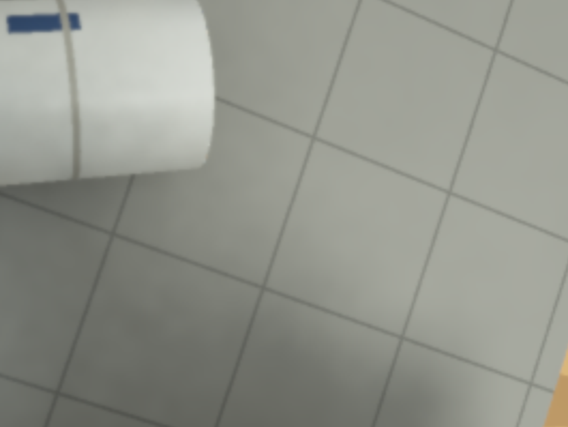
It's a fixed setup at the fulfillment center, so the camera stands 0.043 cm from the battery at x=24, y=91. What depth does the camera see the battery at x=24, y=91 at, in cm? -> 0.043 cm can't be right. It looks like about 12.1 cm.
